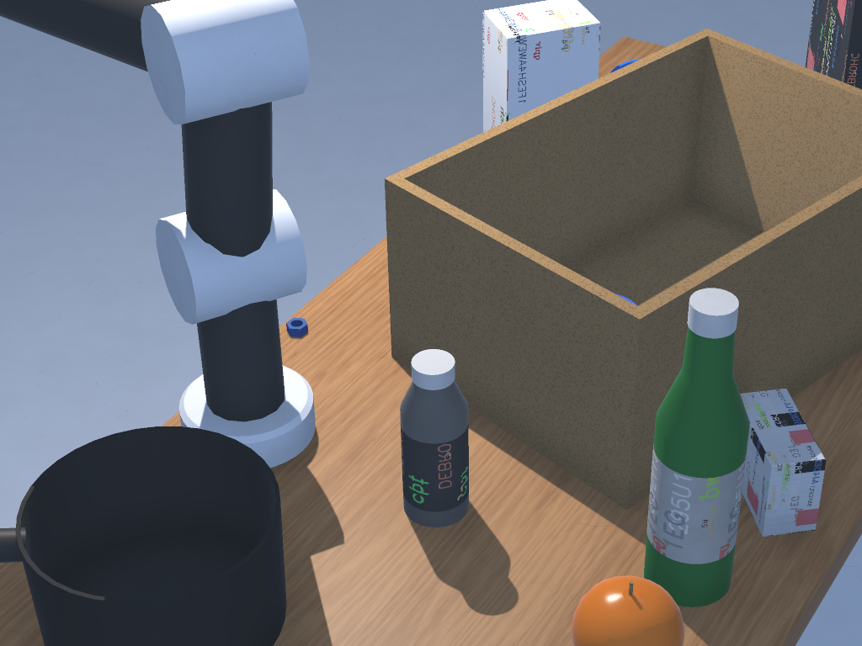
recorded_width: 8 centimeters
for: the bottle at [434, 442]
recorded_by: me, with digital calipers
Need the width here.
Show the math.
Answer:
Real size ≈ 8.0 cm (from the question)
There's nothing to calculate: the width is 8.0 cm.
